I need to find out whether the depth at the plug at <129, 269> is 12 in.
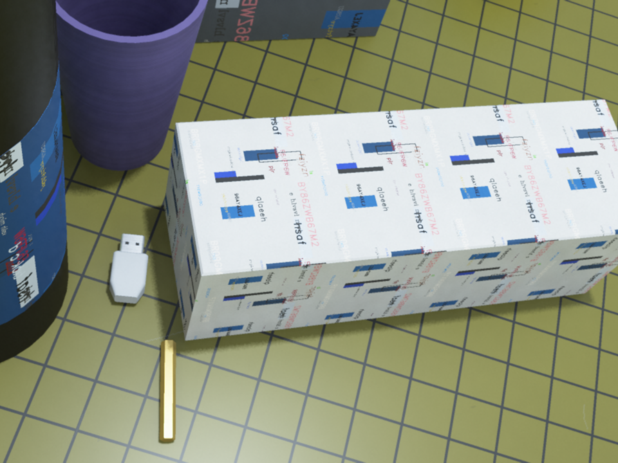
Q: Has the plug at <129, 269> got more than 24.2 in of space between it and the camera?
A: Nope
